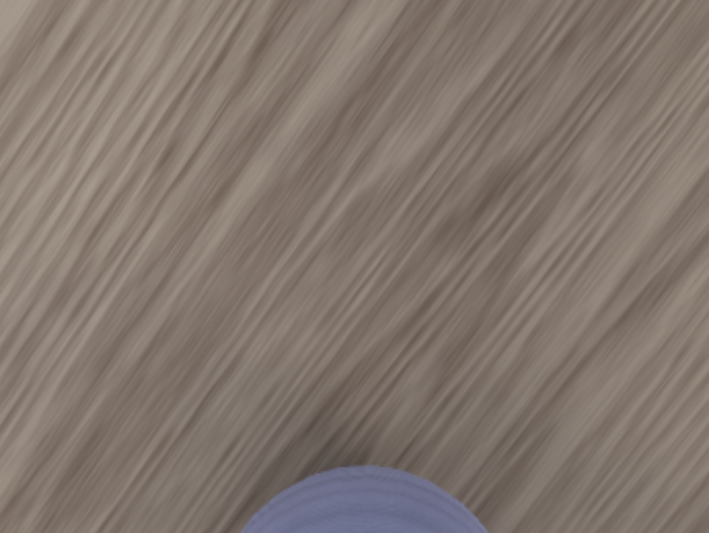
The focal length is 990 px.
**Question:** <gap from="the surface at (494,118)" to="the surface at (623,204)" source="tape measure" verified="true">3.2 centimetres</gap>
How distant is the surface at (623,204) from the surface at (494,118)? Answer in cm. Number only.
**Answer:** 3.2

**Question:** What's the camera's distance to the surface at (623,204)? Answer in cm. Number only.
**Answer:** 20.3

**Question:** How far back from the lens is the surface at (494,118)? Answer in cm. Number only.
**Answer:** 20.1

